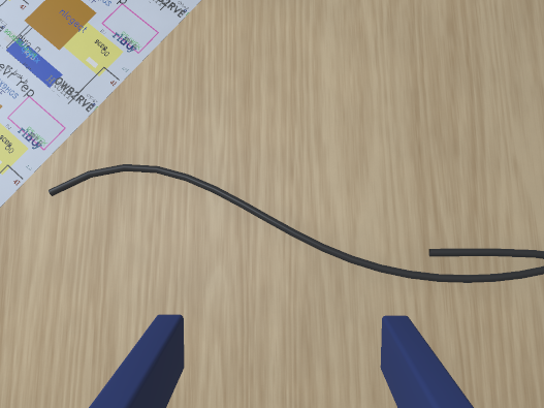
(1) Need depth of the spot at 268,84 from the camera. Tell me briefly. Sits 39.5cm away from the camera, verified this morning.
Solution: You said it's 39.5cm.
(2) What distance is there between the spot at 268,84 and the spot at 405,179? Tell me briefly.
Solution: It comes to 12.4cm.
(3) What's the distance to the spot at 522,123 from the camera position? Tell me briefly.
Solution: 37.6cm from the camera.
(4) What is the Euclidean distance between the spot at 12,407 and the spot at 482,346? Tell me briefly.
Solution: Straight line: 31.8cm.
